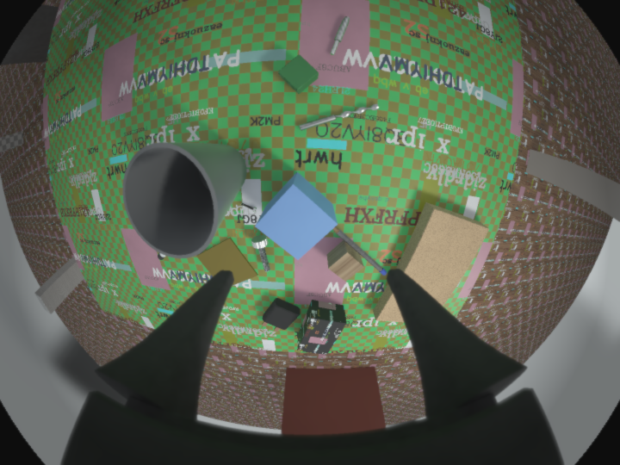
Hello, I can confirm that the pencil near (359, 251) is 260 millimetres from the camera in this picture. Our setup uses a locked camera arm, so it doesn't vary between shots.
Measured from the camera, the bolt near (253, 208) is 238 millimetres away.
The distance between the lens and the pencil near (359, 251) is 260 millimetres.
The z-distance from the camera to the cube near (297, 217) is 190 millimetres.
